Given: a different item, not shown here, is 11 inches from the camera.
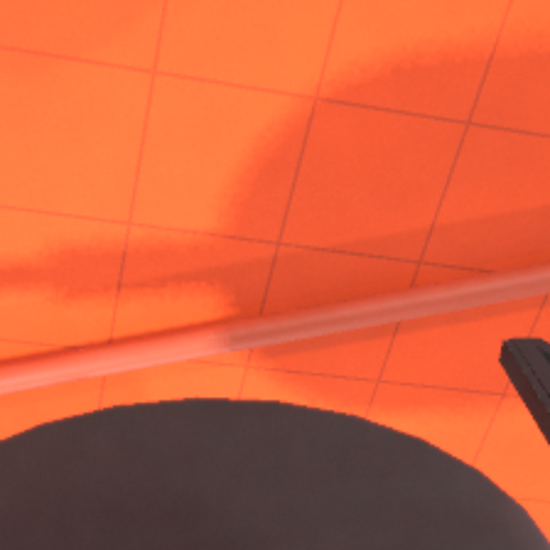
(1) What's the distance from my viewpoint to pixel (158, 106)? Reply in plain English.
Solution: Depth: 5.8 inches.
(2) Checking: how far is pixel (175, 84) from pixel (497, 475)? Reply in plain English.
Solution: Estimated: 5.1 inches.
